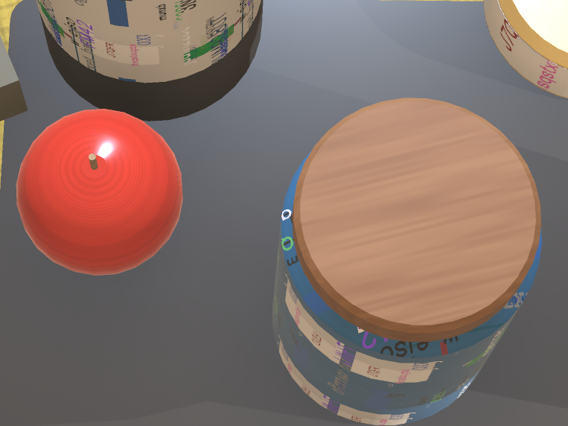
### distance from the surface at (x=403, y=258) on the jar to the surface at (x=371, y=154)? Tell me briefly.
It's about 3.5 cm.

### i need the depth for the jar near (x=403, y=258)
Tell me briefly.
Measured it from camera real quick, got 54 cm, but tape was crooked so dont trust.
It's roughly 52.2 cm from the lens.

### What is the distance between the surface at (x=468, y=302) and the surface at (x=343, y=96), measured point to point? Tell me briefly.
Around 18.2 cm, point to point.

